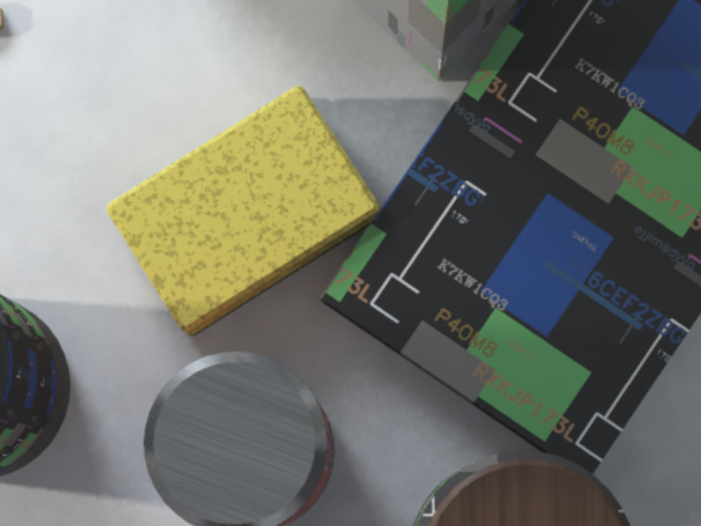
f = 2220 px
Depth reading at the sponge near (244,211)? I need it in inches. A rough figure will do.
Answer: Approximately 35 inches
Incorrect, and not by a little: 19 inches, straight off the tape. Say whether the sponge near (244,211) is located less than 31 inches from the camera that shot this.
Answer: Yes
